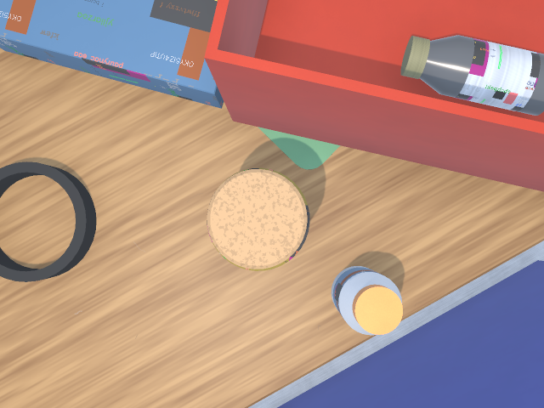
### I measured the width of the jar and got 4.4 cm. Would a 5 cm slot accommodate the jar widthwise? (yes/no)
yes

